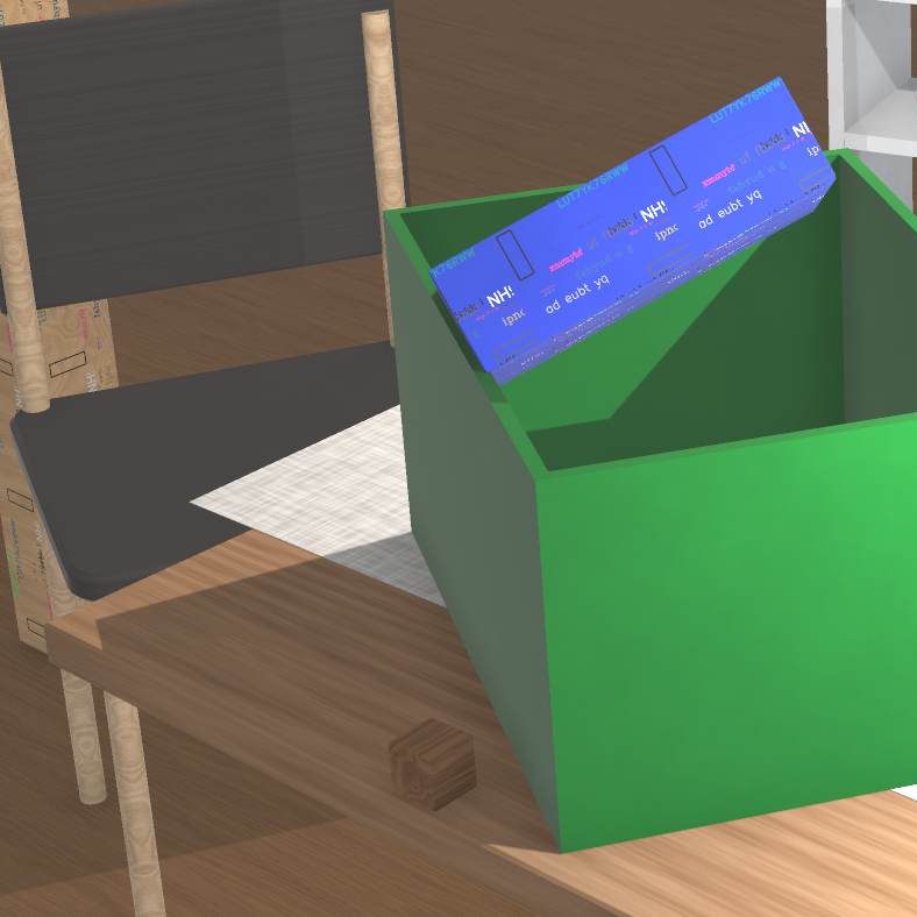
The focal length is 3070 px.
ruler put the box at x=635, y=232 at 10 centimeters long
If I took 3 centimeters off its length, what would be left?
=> 7 centimeters
